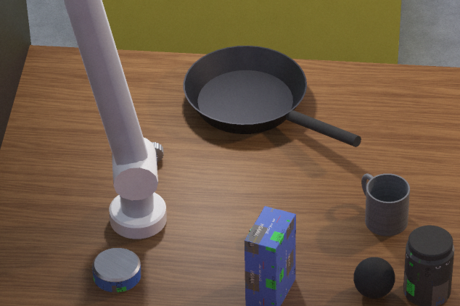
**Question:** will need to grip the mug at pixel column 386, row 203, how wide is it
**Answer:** roughly 8 cm

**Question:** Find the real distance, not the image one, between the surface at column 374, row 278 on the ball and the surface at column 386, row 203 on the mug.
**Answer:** roughly 17 cm

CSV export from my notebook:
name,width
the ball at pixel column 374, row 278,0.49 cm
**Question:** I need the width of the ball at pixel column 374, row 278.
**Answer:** That 0.49 cm doesn't fit this picture. I'd estimate 7 cm.

